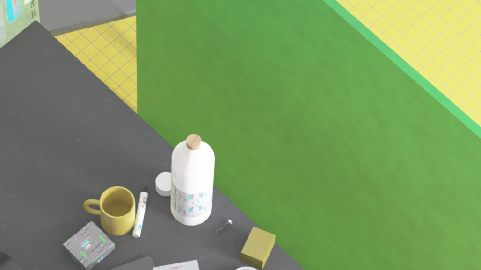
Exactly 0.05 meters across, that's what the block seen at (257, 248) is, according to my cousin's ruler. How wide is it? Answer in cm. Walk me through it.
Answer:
Actual size = 5.0 cm (from the question)
No estimate is needed, so the answer is 5.0 cm.
